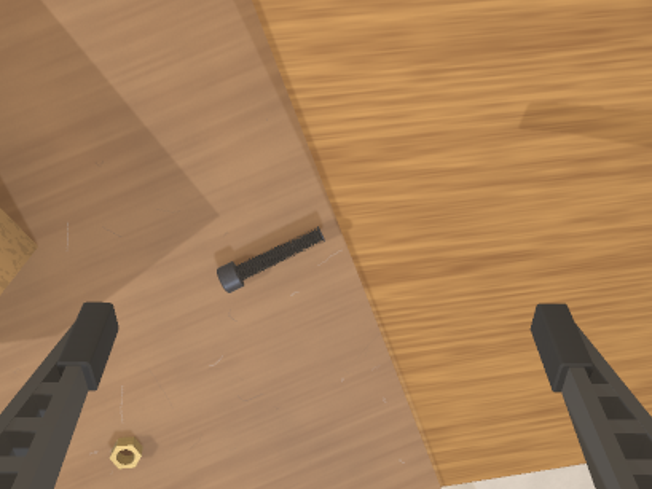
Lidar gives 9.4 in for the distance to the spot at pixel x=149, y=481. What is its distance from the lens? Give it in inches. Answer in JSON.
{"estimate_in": 9.4}
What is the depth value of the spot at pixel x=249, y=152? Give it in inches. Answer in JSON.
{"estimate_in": 8}
